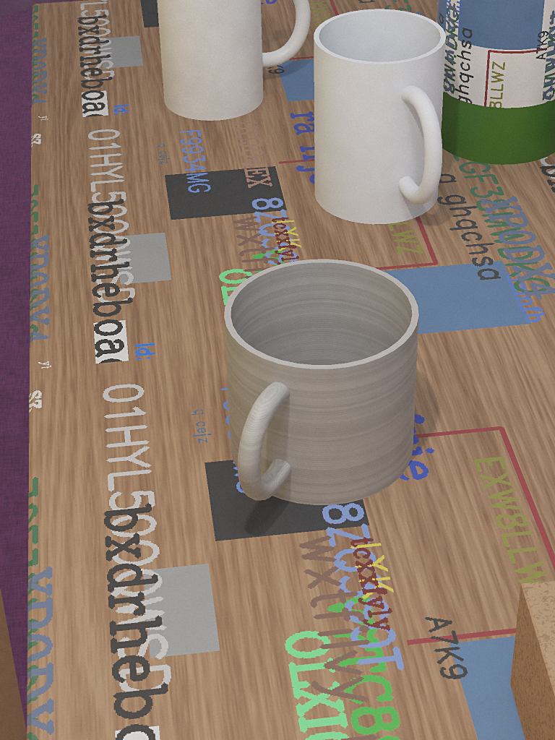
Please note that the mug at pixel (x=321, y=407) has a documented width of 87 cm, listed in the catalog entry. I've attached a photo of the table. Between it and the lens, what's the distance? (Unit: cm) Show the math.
87 cm can't be right, so I'll go by the picture.
Physical span ~ 8.7 cm
Edges: (227, 382), (415, 382)
Apparent span = 415 - 227 = 188 px
Focal length ~ 1500 px
Distance from the camera = focal length * physical span / apparent span = 1500 * 8.7 / 188 = 69.4 cm
